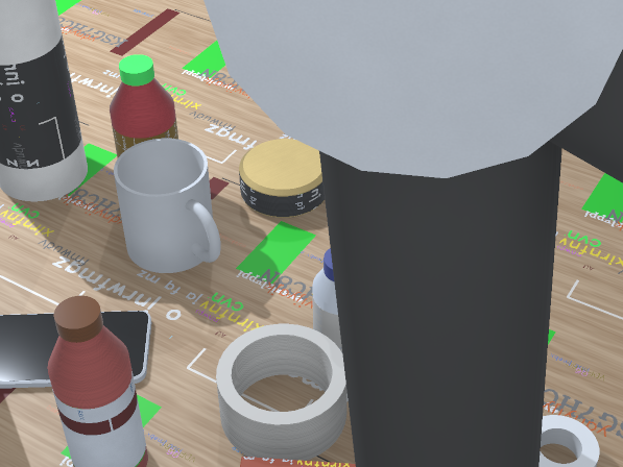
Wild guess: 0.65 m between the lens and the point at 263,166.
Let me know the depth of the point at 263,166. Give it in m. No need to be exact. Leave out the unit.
1.01

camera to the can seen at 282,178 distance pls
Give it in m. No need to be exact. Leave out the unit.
0.99

